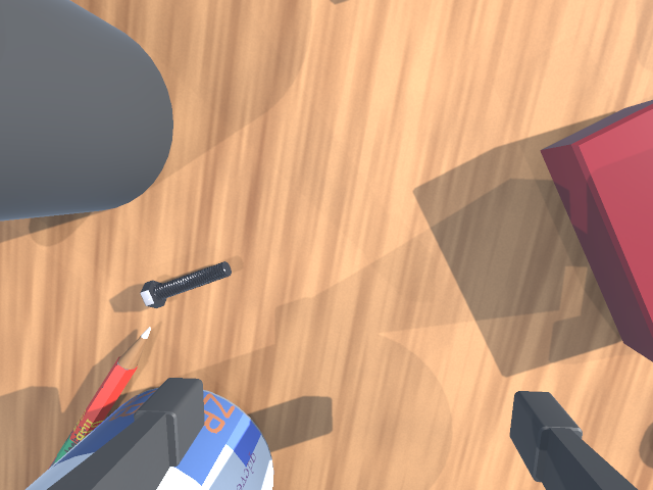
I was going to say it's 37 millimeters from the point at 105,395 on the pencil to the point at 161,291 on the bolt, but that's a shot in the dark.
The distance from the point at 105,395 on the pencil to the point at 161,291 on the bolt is 50 millimeters.
